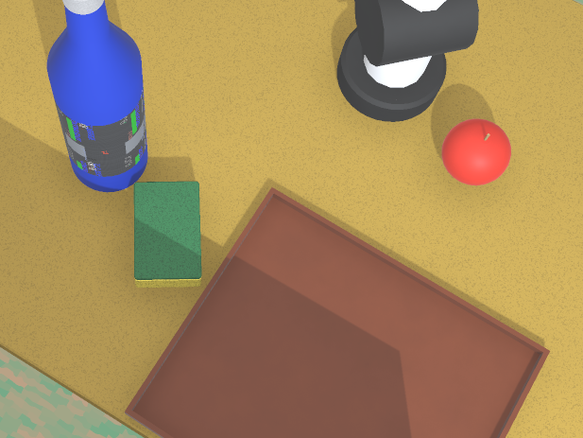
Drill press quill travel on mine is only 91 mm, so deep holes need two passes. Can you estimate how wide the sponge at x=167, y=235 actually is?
About 60 mm.

